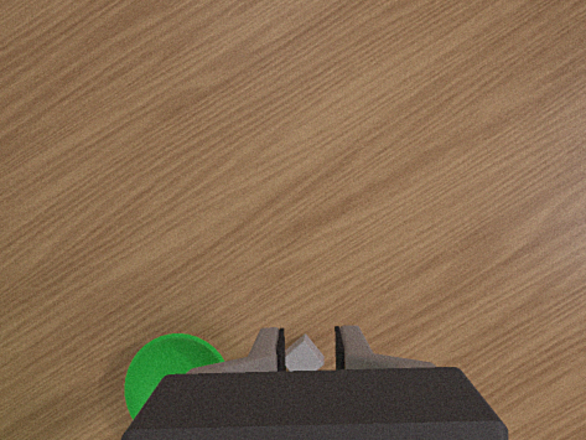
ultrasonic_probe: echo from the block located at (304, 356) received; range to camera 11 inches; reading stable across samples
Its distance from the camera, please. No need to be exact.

11 inches.

